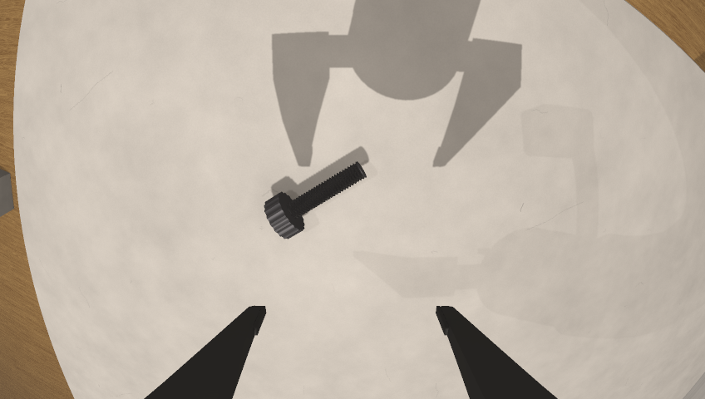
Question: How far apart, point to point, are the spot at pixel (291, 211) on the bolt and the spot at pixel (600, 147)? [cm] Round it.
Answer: 24 centimetres

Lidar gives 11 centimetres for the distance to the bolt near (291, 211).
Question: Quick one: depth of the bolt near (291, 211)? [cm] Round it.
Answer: 11 centimetres

